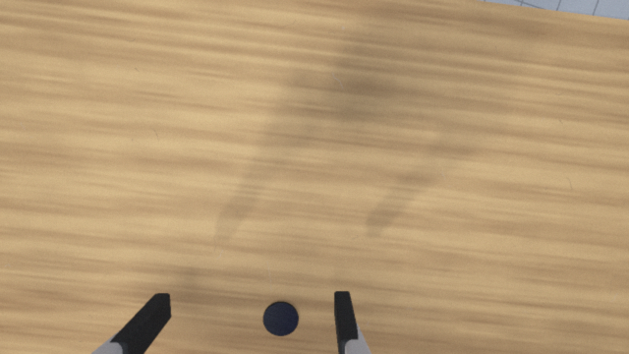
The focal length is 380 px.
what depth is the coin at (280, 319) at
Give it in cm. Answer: 20
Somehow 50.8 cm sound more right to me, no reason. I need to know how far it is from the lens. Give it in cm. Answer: 20
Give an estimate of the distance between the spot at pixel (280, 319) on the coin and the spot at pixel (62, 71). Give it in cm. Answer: 16.5
